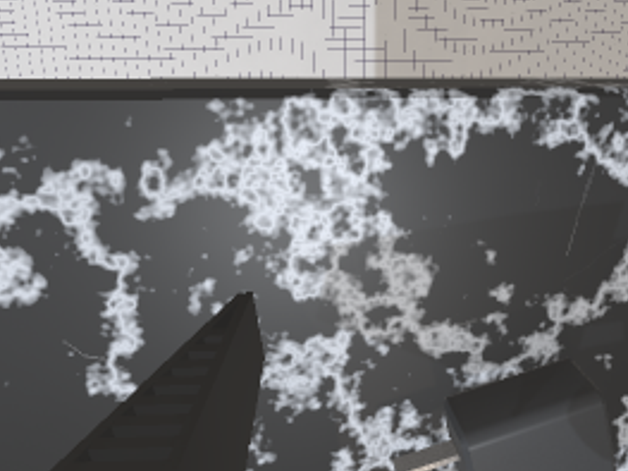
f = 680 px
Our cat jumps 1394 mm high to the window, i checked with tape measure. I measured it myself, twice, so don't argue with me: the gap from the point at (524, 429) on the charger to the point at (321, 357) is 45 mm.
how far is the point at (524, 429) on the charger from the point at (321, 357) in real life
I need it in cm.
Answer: 4.5 cm
